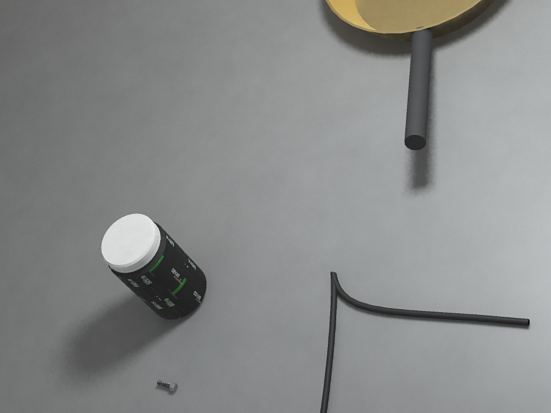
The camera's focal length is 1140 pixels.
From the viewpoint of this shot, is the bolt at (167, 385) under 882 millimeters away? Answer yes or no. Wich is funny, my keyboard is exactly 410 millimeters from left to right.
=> no
